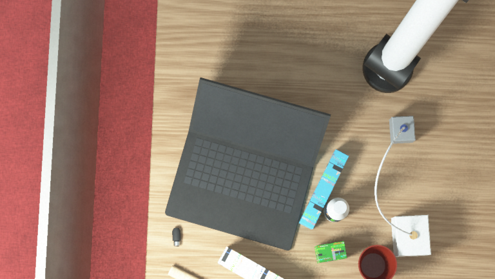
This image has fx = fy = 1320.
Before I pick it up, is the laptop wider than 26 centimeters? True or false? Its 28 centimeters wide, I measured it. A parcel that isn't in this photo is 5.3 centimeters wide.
True
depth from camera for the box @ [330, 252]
Roughly 276 centimeters
